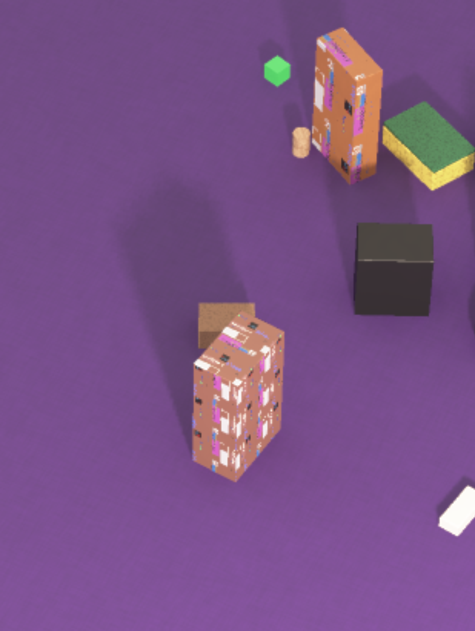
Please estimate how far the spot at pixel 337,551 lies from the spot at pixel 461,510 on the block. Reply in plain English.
Straight line: 0.15 metres.
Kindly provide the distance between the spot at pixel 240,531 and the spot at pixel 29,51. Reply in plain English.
Roughly 0.83 metres in a straight line.
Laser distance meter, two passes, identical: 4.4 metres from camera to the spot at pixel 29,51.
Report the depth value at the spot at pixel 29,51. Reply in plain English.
The depth is 4.4 metres.
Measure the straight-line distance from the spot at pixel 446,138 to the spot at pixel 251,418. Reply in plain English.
0.56 metres
